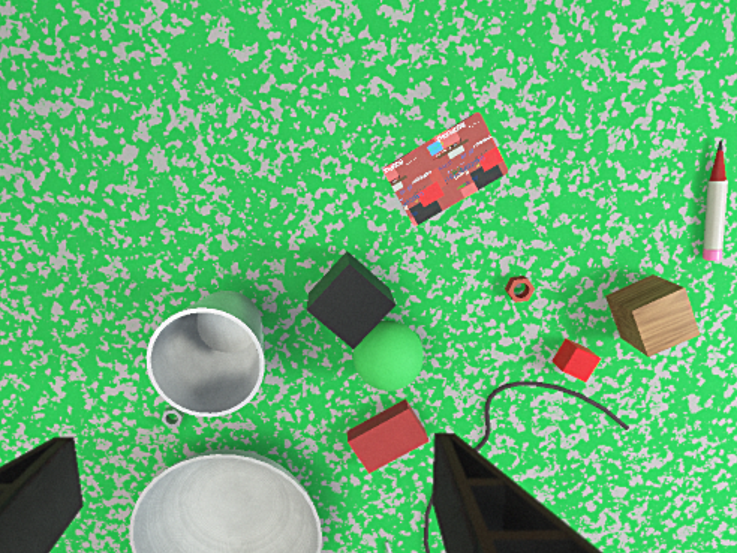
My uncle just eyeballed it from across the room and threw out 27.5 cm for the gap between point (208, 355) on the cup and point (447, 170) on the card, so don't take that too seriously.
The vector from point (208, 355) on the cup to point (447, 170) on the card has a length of 24.5 cm.
